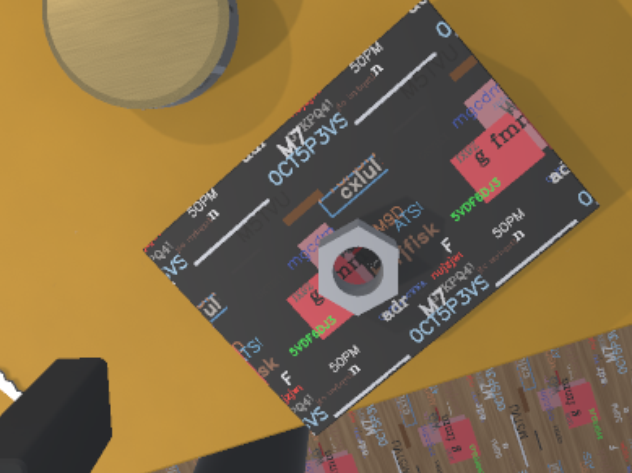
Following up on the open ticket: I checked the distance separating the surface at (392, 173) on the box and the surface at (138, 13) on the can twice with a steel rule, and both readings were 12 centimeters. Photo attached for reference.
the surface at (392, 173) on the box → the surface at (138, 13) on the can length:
12 centimeters
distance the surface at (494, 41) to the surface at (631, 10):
6 centimeters
